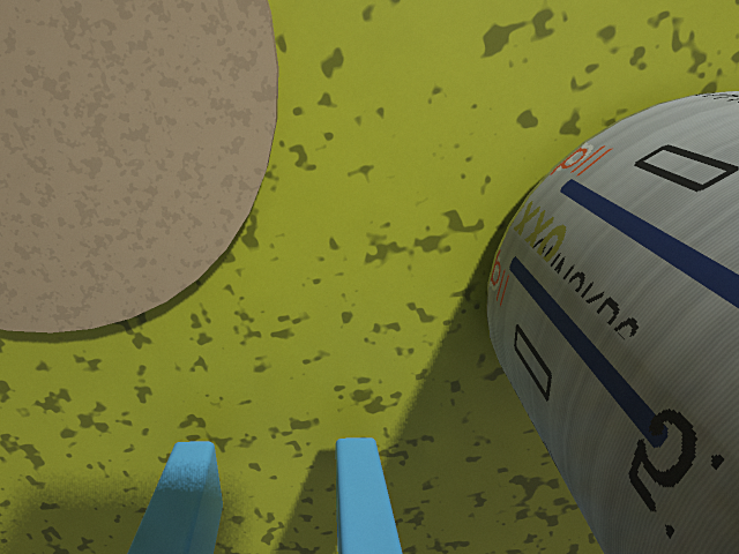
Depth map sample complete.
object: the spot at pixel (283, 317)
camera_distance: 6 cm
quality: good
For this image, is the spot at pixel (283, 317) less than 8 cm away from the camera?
Yep

